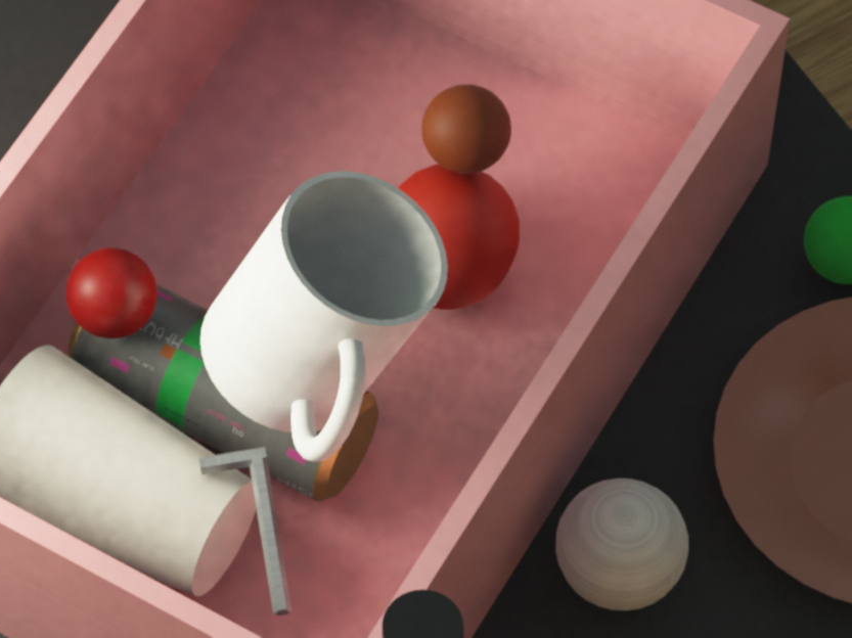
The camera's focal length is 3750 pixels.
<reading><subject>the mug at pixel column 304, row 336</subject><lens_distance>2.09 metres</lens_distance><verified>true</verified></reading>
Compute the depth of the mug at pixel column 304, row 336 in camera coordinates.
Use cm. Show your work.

Distance ~ 209.0 cm (given)
Answer: 209.0 cm
